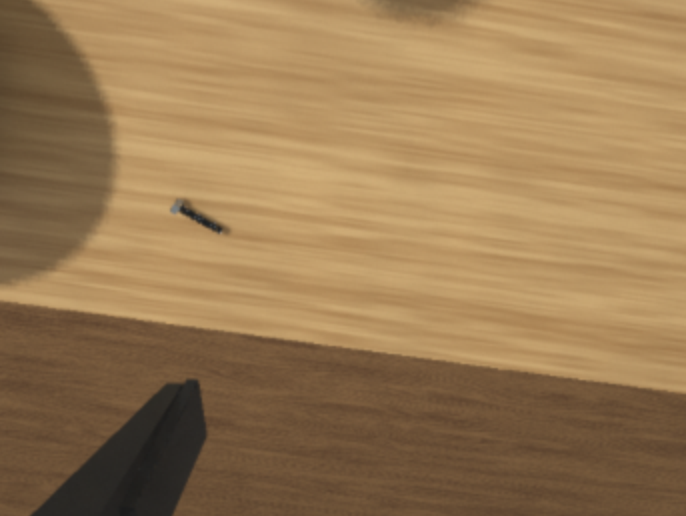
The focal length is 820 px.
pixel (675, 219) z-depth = 39.4 cm
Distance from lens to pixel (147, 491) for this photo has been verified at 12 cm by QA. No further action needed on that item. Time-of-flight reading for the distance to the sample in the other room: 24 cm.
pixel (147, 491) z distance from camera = 12 cm
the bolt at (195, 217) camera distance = 44.1 cm
